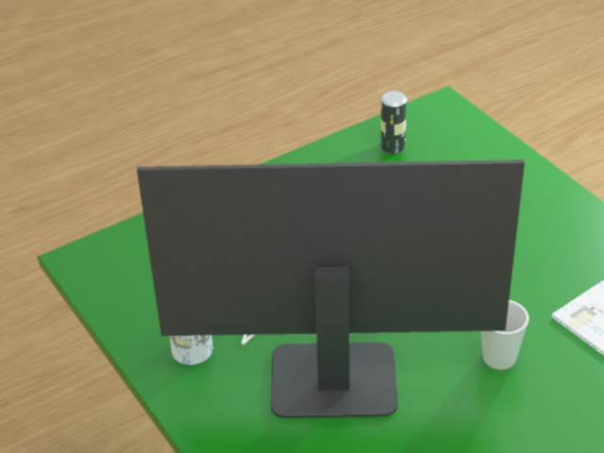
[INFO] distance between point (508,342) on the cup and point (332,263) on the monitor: 37 cm.
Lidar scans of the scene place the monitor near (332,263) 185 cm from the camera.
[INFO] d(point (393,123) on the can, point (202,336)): 65 cm.
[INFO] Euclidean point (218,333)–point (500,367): 47 cm.
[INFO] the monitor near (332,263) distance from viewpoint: 185 cm.
